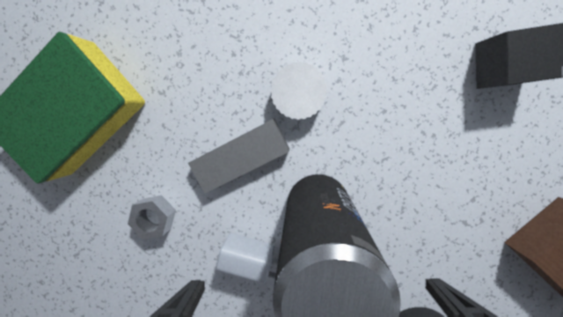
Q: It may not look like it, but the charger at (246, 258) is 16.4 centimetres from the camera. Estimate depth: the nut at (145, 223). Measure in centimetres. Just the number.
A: 18.5
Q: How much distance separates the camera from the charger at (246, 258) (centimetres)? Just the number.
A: 16.4
